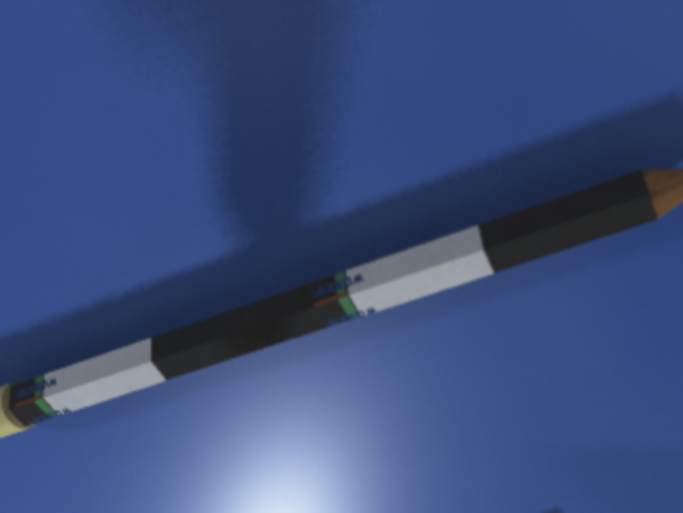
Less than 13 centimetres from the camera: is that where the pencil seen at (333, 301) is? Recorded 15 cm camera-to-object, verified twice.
no

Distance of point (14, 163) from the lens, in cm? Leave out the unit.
15.6

